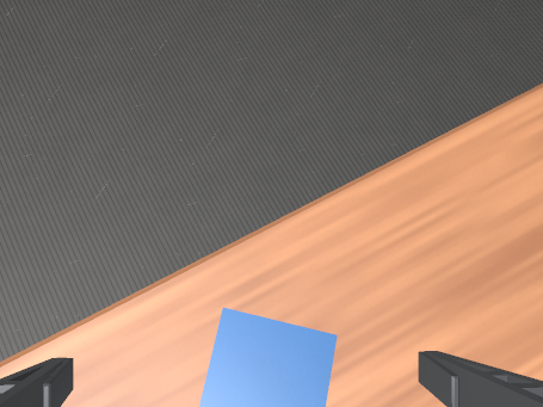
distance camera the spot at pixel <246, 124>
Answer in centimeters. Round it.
120 cm

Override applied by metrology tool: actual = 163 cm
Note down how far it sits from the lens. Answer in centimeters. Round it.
163 cm

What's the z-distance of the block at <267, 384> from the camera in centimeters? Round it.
19 cm

